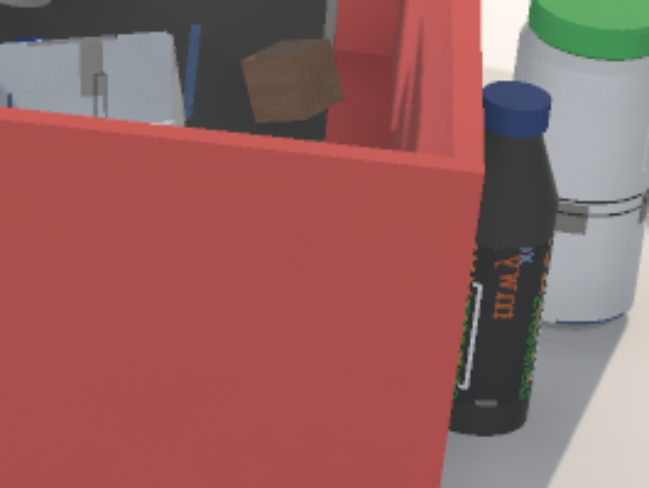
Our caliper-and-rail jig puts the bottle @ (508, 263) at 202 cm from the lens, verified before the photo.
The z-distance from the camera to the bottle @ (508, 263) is 202 cm.
